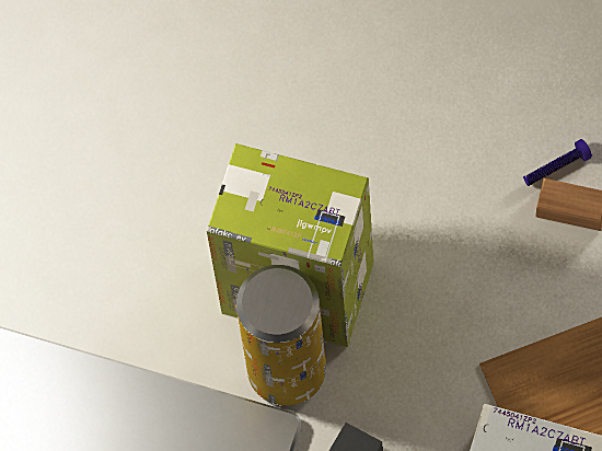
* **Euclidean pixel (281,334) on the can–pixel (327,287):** 0.06 m
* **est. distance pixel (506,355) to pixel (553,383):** 0.04 m
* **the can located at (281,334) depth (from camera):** 2.14 m
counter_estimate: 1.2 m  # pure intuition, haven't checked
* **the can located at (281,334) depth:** 2.14 m
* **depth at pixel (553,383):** 2.26 m
